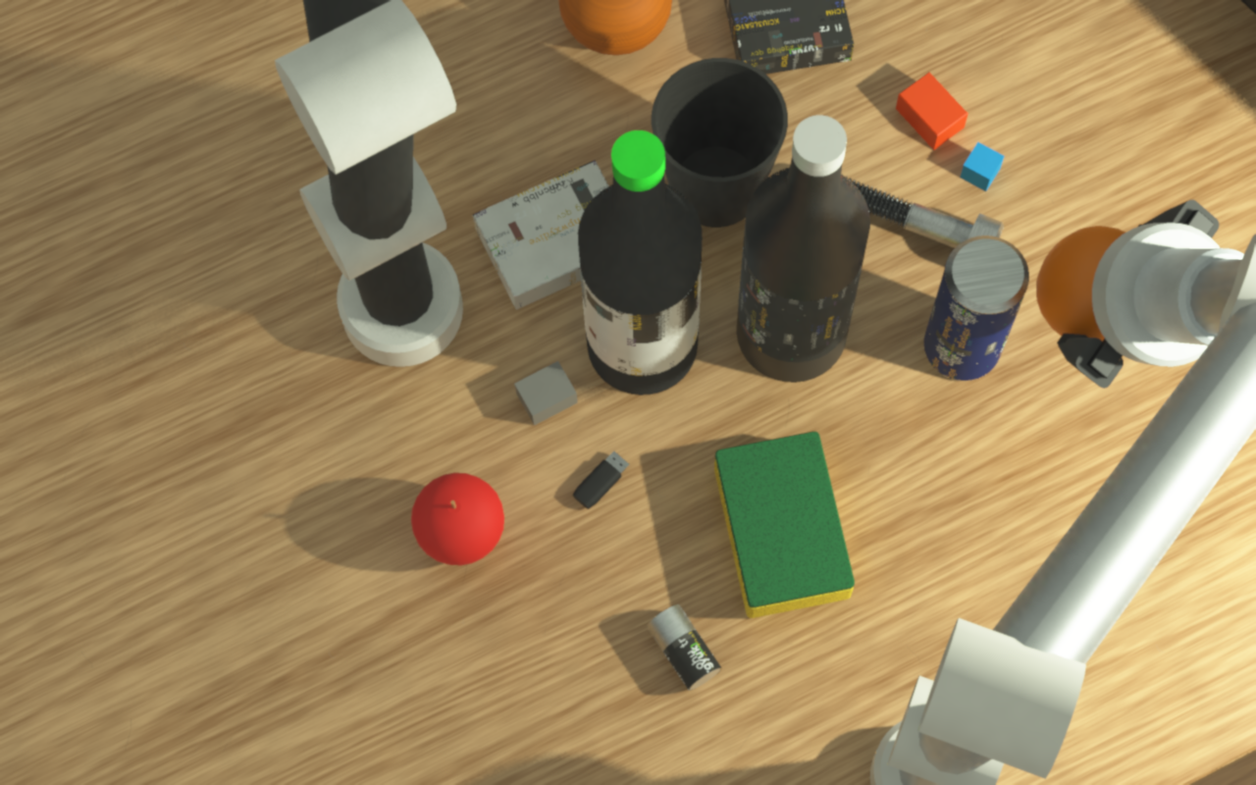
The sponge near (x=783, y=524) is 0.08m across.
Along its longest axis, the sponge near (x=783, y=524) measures 0.12m.
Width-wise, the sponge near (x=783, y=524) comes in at 0.08m.
